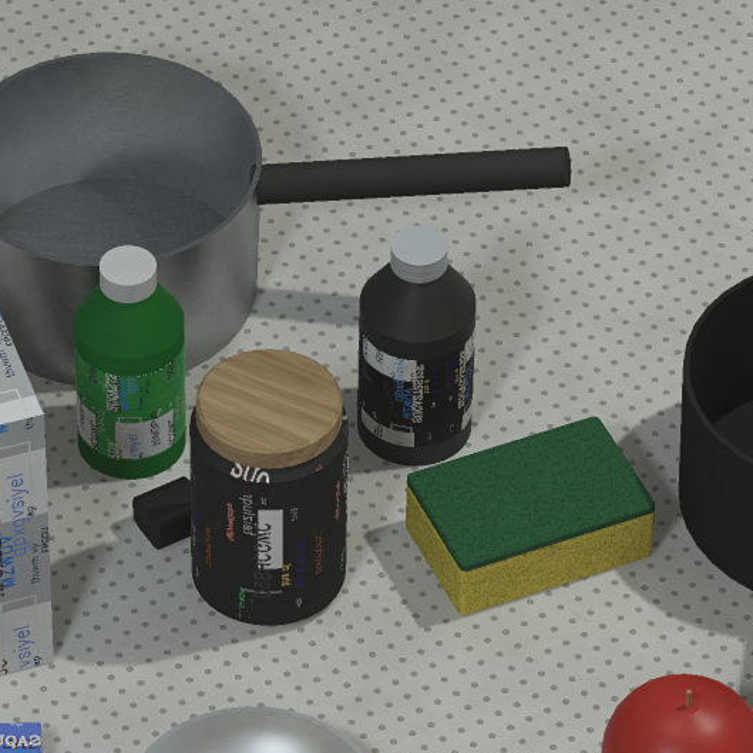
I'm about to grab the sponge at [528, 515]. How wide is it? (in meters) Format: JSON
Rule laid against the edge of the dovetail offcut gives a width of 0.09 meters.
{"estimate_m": 0.08}

